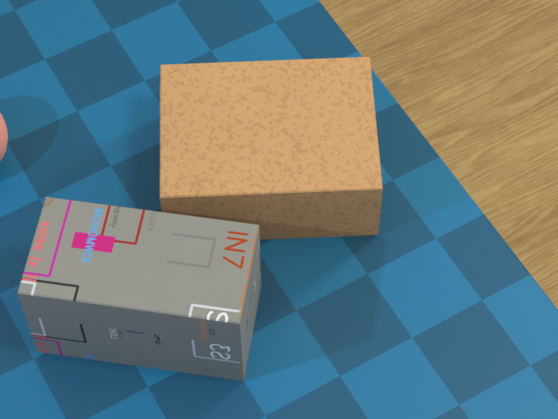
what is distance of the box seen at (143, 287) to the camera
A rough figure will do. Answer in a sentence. Along the camera's viewing axis, the box seen at (143, 287) is 0.78 meters out.
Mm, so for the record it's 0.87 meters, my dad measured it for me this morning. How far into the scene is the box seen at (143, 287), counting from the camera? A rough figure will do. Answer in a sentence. The range from the camera to the box seen at (143, 287) is 0.87 meters.
